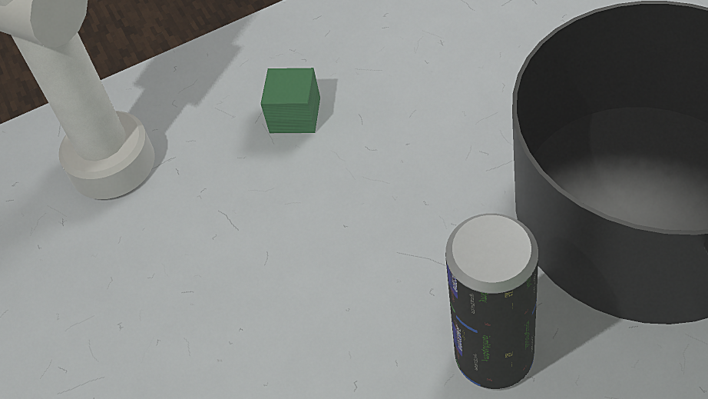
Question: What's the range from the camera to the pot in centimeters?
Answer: 73 centimeters

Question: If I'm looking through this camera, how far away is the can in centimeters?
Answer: 53.2 centimeters

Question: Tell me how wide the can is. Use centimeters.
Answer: 5 centimeters

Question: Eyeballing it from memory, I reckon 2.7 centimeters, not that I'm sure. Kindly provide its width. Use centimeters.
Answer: 5 centimeters

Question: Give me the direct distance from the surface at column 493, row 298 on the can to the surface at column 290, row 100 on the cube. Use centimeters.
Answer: 28.8 centimeters

